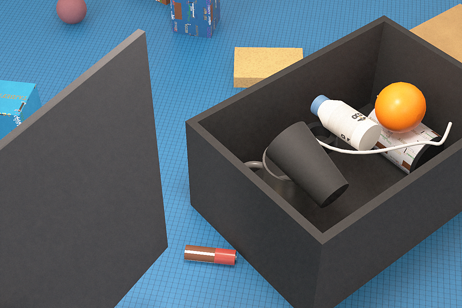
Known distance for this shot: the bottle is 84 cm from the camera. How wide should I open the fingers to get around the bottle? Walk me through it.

Distance = 84.0 cm (as stated)
Endpoints: (336, 135), (353, 108)
Size in the image = sqrt((353 - 336)^2 + (135 - 108)^2) = 32 px
Focal length ≈ 730 px
Physical size = distance * size in the image / focal length = 84.0 * 32 / 730 = 3.7 cm
